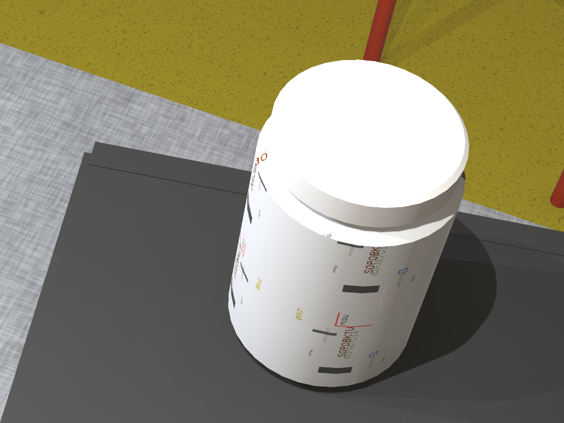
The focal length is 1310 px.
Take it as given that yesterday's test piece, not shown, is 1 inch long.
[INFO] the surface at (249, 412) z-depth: 21 inches
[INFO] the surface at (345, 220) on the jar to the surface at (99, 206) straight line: 6 inches
